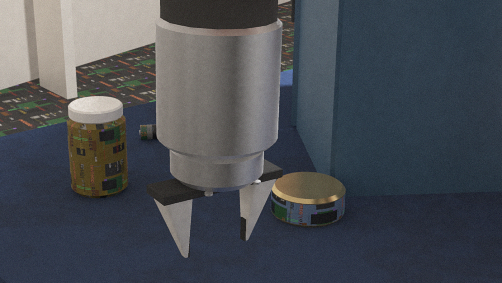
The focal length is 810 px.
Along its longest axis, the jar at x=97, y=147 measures 122 millimetres.
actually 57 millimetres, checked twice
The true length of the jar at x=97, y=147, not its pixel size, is 57 millimetres.
